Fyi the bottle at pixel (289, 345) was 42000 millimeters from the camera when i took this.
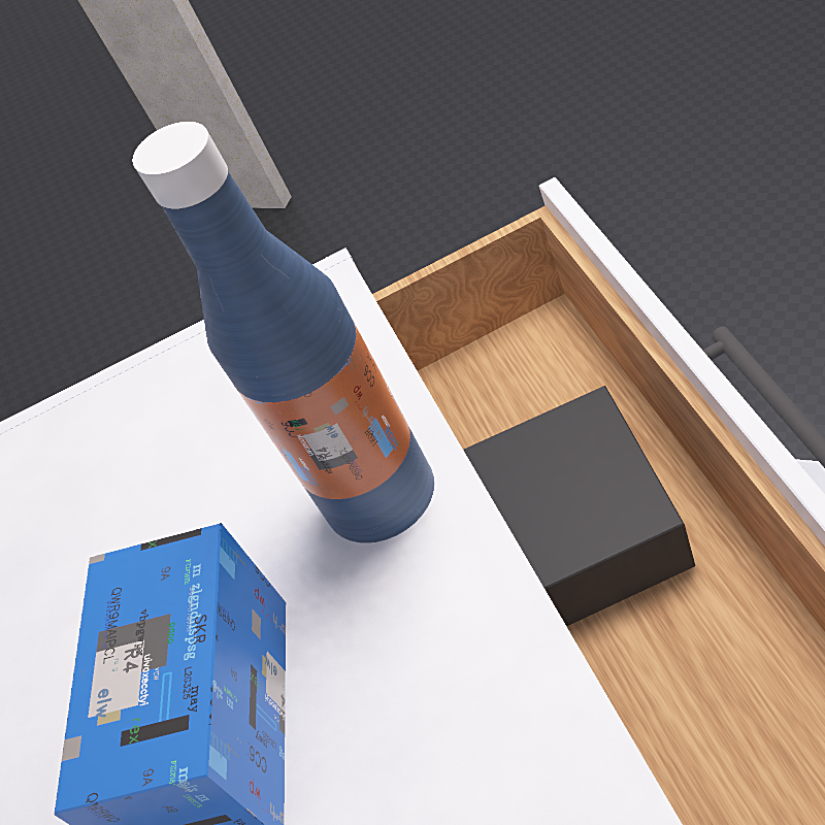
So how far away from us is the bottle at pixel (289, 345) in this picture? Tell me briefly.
It looks closer to 494 millimeters, so I'd double-check that 42000 millimeters.
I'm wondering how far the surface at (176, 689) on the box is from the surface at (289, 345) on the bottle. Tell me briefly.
The distance is about 147 millimeters.
